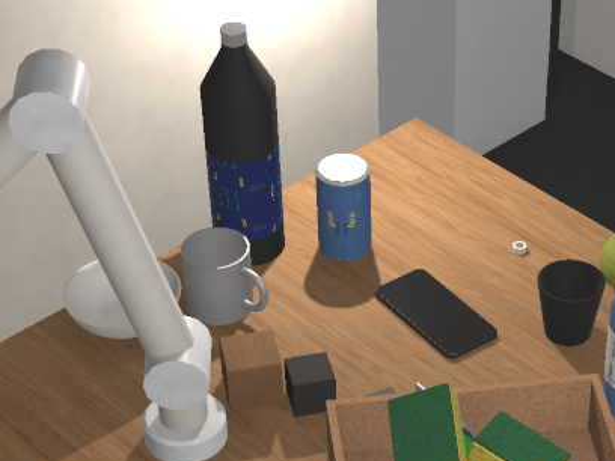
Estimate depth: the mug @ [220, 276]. 215 cm
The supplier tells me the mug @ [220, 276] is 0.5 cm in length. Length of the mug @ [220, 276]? About 12 cm, going by the photo. Is 0.5 cm a typo?
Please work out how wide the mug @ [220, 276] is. 8 cm
